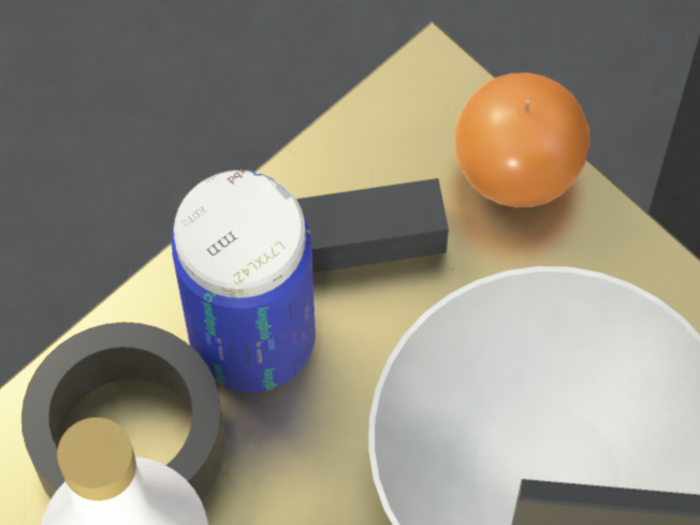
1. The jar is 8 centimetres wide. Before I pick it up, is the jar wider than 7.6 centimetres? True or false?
true
